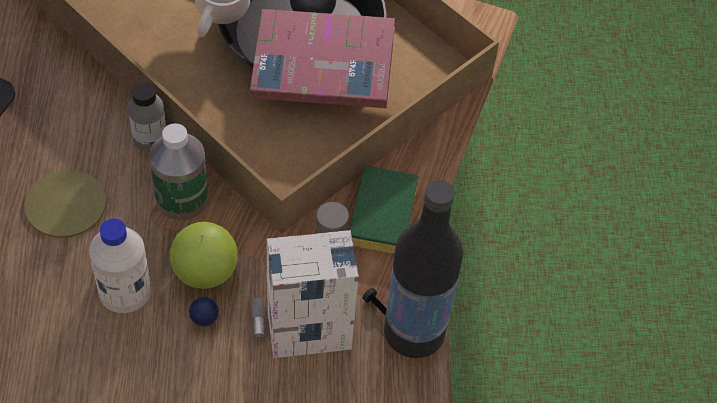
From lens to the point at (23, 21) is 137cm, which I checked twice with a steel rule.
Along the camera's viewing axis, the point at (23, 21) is 137cm out.
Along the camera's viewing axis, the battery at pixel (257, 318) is 117cm out.
